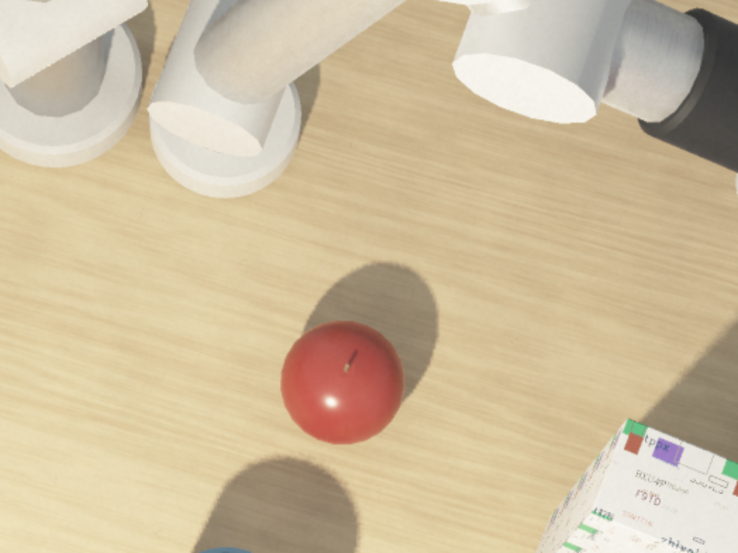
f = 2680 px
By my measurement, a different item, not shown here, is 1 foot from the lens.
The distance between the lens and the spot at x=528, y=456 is 5 feet.
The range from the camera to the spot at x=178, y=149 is 5 feet.
